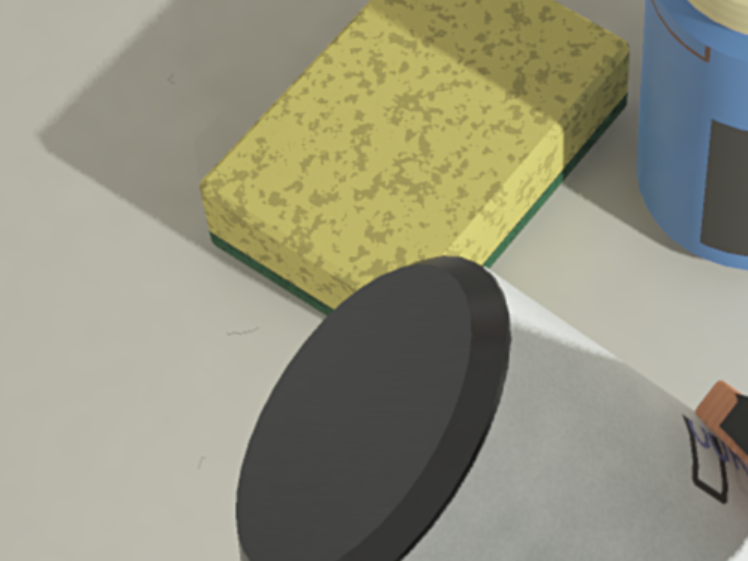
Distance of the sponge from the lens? About 67.5 centimeters
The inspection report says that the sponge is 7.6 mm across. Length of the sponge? About 11.3 centimeters
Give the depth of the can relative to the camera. About 38.6 centimeters
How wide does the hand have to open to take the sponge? That 7.6 mm doesn't fit this picture. I'd estimate 7.6 centimeters.
